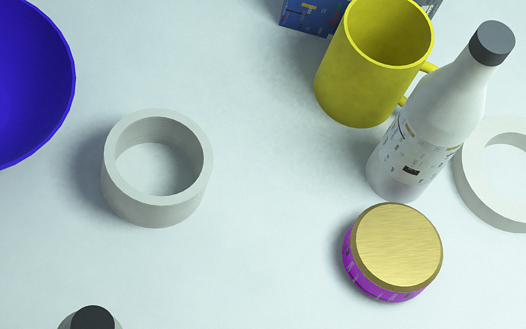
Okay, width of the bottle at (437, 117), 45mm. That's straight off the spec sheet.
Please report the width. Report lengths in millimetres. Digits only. 45
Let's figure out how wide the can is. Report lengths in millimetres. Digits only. 65
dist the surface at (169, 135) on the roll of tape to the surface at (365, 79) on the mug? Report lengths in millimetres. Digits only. 140
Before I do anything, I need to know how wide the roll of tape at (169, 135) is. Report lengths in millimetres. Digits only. 70
